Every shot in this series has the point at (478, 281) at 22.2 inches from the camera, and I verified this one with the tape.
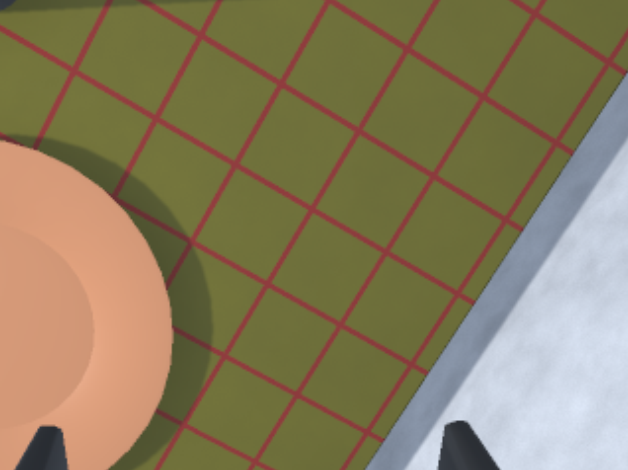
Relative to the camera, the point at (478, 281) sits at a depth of 22.2 inches.
